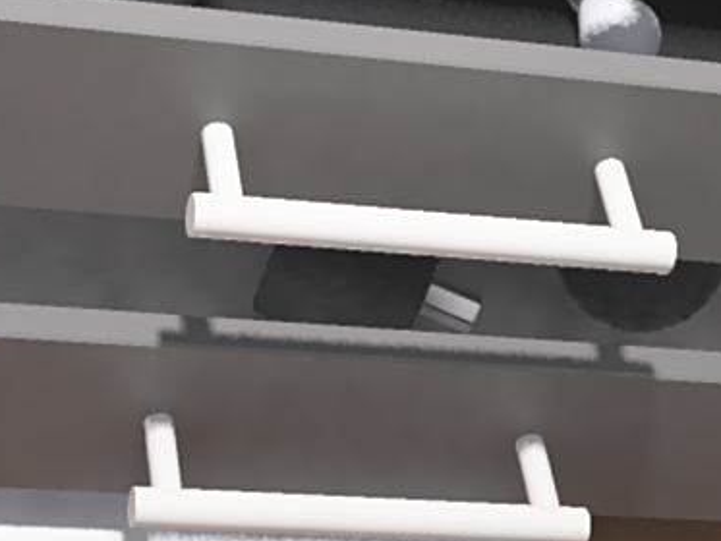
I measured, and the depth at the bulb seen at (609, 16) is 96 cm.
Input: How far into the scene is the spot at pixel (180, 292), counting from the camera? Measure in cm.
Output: That's 100 cm.
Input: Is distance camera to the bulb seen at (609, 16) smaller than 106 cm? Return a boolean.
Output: True
